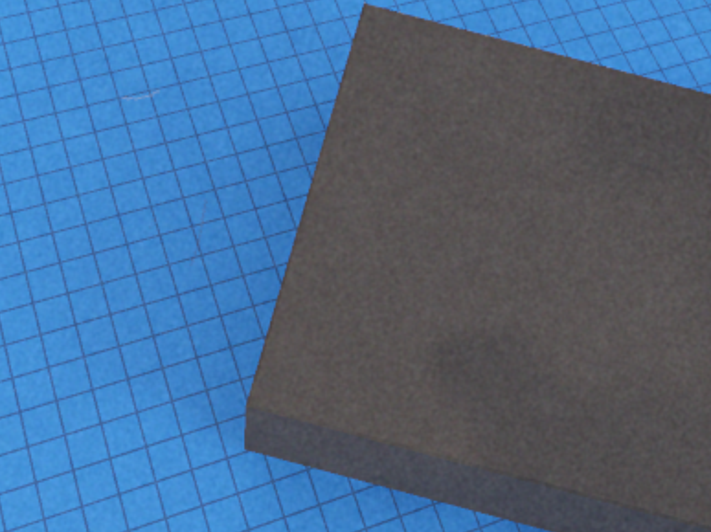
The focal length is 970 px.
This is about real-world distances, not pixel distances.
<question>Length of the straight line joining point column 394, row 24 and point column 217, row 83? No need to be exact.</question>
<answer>Looks like 8 cm.</answer>
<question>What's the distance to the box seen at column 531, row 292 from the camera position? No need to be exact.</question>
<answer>That's 26 cm.</answer>
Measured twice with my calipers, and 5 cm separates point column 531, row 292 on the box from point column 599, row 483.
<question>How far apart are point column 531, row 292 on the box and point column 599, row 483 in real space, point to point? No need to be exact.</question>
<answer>I get 5 cm.</answer>
